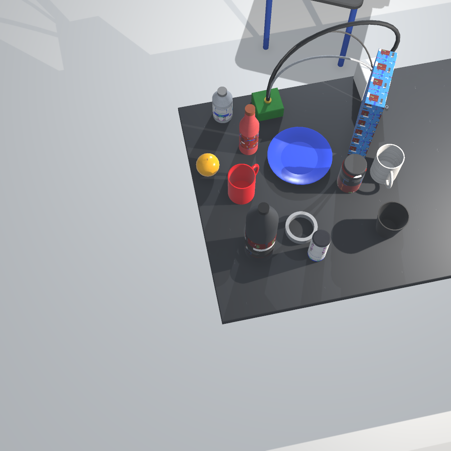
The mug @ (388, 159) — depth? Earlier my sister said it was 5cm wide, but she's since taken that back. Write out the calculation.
True size ≈ 7.9 cm
Edges: (374, 158), (398, 170)
Apparent size = √((398 − 374)² + (170 − 158)²) = 27 px
Focal length ≈ 700 px
Distance = focal length × true size / apparent size = 700 × 7.9 / 27 = 204.8 cm
